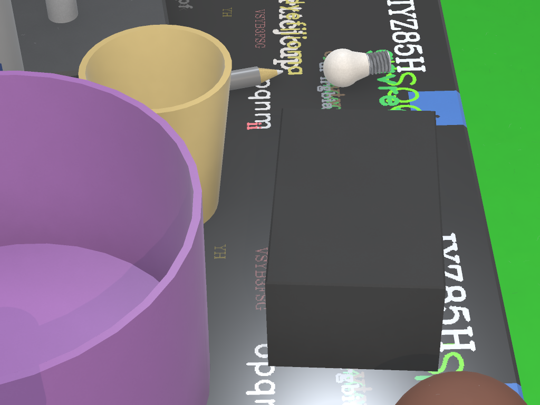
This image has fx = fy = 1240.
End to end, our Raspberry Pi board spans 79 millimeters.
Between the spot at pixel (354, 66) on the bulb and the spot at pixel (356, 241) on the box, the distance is 170 millimeters.
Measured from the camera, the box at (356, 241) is 487 millimeters away.
